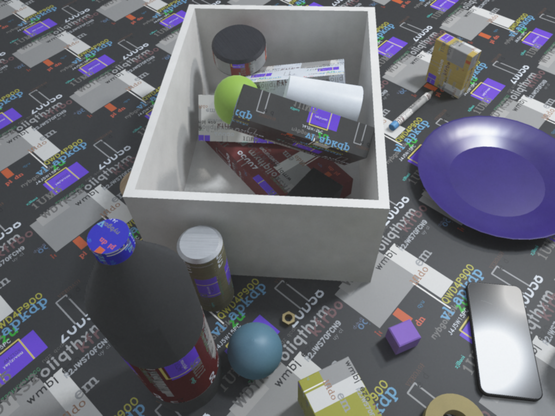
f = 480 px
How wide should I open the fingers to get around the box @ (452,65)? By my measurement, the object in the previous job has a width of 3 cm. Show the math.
Depth ≈ 85.2 cm
Endpoints: (431, 58), (473, 73)
Size in pixels = √((473 − 431)² + (73 − 58)²) = 45 px
Physical size = depth × size in pixels / focal length = 85.2 × 45 / 480 = 8.0 cm
